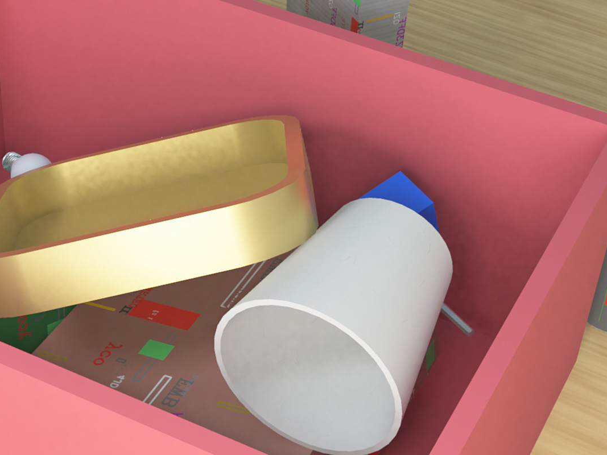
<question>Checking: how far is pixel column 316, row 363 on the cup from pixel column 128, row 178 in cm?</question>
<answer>About 18.1 centimetres, straight-line.</answer>
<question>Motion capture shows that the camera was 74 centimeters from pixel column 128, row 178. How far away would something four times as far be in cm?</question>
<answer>It works out to 296 centimetres.</answer>
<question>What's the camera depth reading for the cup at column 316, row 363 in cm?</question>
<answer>The depth is 63 centimetres.</answer>
